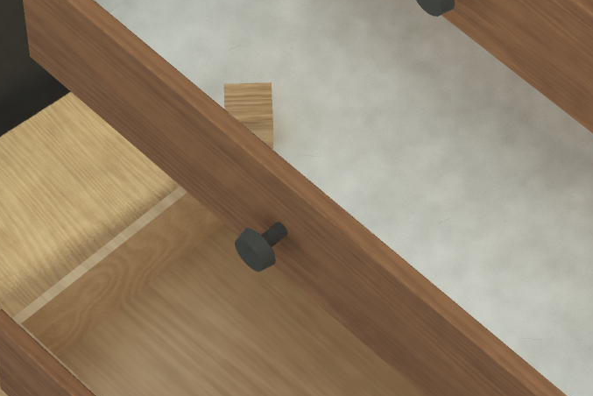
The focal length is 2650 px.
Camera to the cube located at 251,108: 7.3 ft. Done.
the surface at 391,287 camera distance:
6.7 ft
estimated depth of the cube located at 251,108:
7.3 ft
